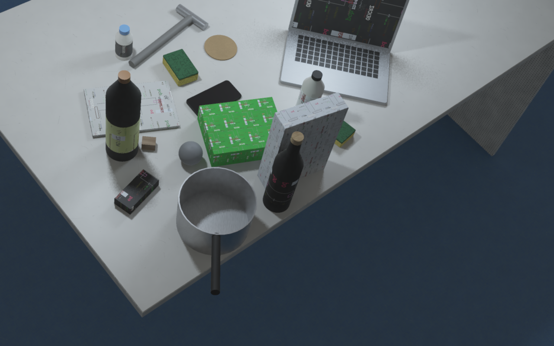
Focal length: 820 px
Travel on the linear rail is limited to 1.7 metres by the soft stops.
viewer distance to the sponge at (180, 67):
2.38 metres
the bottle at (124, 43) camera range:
2.34 metres
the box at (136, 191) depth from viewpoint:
2.13 metres
